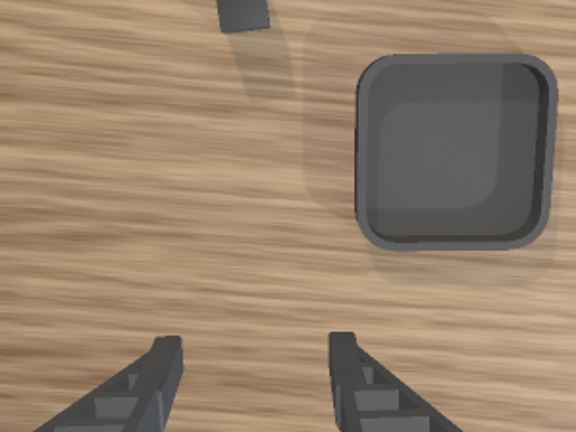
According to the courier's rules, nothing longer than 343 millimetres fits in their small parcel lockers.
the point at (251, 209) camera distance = 462 millimetres.
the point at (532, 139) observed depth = 446 millimetres.
